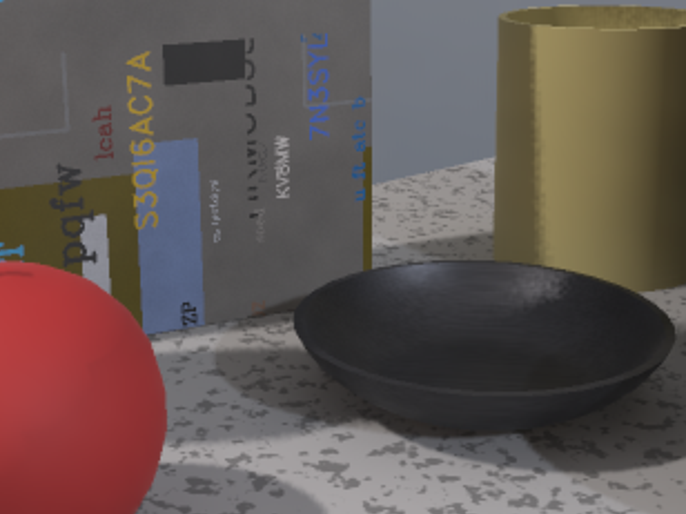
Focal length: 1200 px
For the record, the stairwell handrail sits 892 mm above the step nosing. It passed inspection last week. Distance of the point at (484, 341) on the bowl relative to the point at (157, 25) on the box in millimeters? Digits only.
159

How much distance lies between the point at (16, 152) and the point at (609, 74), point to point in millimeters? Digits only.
223

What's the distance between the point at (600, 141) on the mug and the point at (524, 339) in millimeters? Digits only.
93

